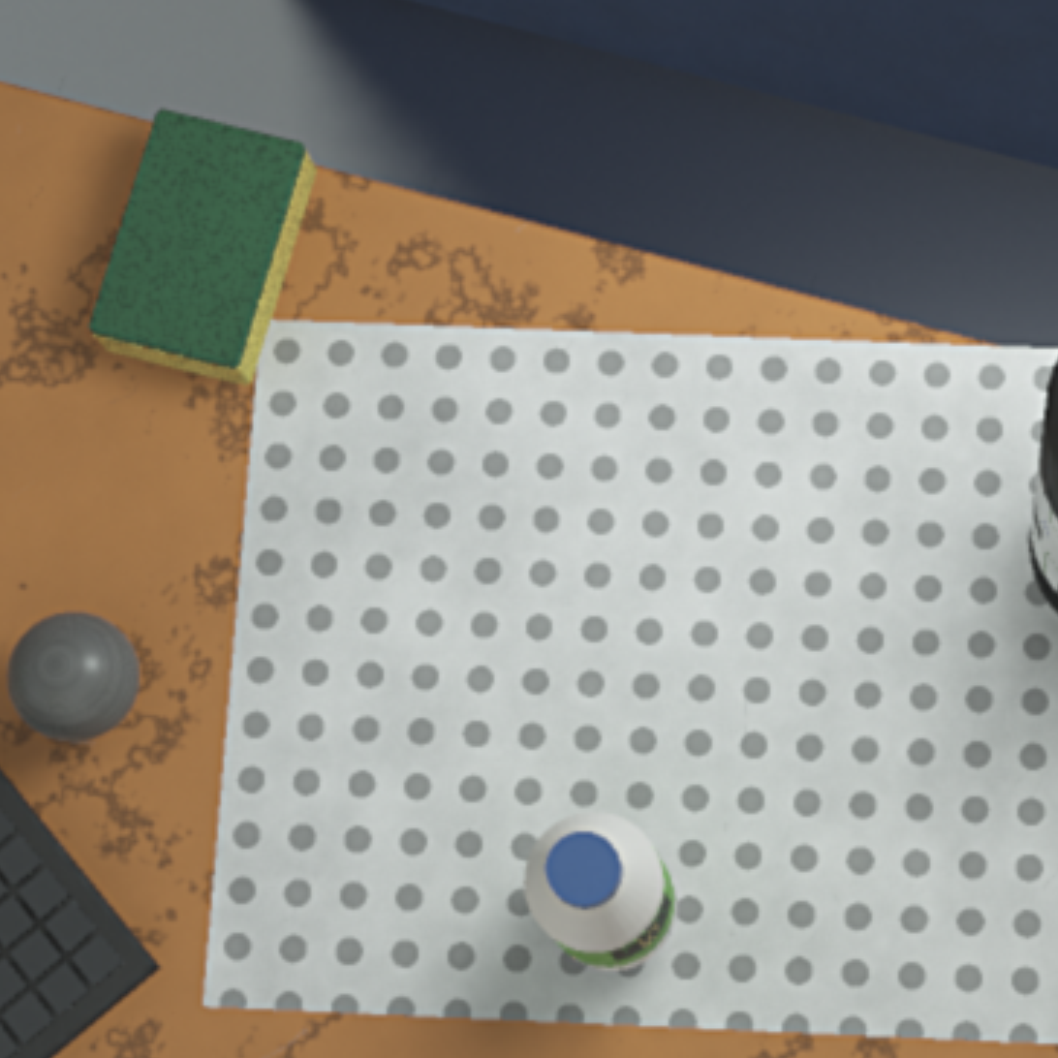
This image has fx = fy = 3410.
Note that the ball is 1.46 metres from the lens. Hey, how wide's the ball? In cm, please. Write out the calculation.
Distance from the camera = 146.0 cm (from the question)
Edge pixels: (7, 675), (138, 675)
Size in pixels = 138 - 7 = 131 px
Actual size = distance from the camera × size in pixels / focal length = 146.0 × 131 / 3410 = 5.6 cm
